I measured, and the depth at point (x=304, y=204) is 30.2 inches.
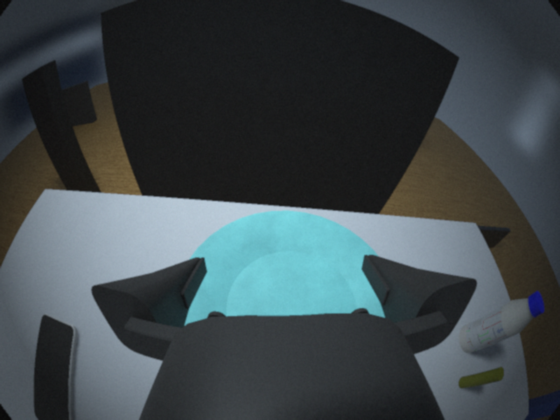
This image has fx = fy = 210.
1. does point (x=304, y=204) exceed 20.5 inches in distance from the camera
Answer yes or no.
yes
